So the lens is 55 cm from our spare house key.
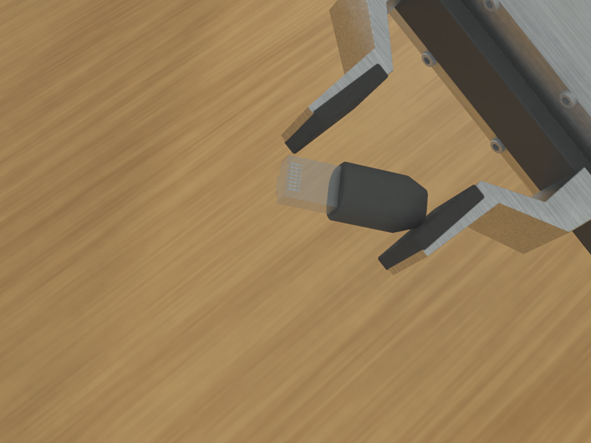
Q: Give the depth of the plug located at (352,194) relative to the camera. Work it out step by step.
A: Real size: about 4.1 cm
Edge pixels: (277, 178), (426, 209)
Size in pixels = sqrt((426 - 277)^2 + (209 - 178)^2) = 152 px
Focal length: about 1160 px
Depth = focal length * real size / size in pixels = 1160 * 4.1 / 152 = 31.3 cm
